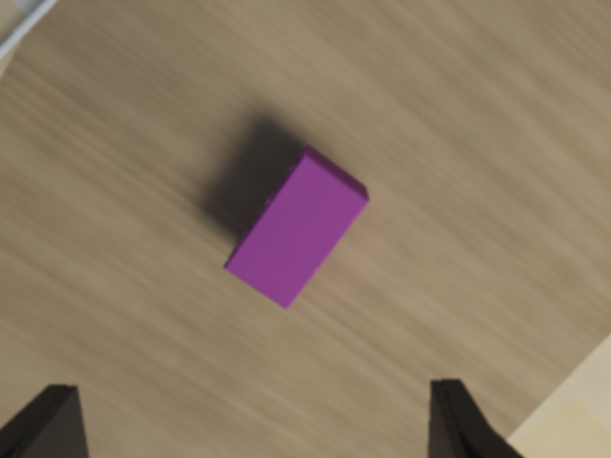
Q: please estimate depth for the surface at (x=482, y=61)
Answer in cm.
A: Around 22.8 cm
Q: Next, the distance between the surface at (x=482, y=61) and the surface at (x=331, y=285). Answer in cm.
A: Around 11.1 cm
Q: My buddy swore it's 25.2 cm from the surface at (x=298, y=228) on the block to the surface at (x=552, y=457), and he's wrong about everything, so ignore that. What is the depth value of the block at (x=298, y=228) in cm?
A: Around 21.8 cm
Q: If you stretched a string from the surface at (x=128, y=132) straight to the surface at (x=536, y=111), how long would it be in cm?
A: Around 16.5 cm
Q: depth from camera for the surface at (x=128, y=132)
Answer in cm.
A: Around 24.3 cm
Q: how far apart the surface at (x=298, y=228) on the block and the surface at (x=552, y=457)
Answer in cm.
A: Around 17.4 cm
